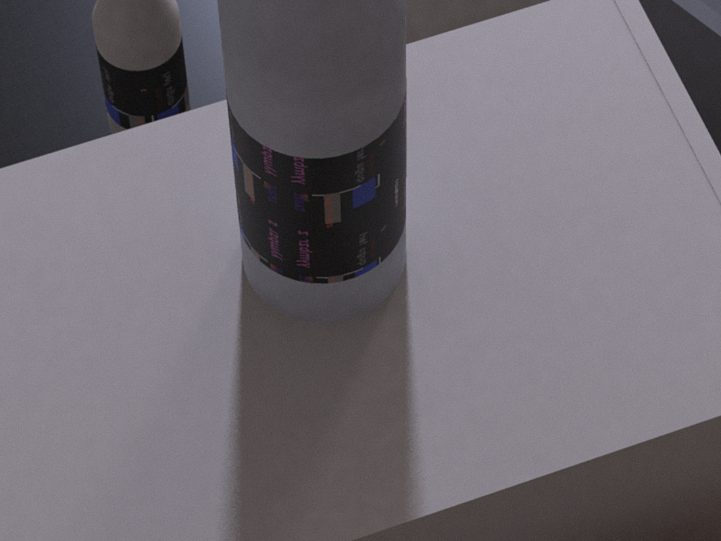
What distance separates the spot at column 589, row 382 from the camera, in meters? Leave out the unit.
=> 1.39
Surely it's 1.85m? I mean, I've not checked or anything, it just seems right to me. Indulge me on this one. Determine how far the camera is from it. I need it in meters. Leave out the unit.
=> 1.39
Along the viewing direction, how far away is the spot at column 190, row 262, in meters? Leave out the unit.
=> 1.43
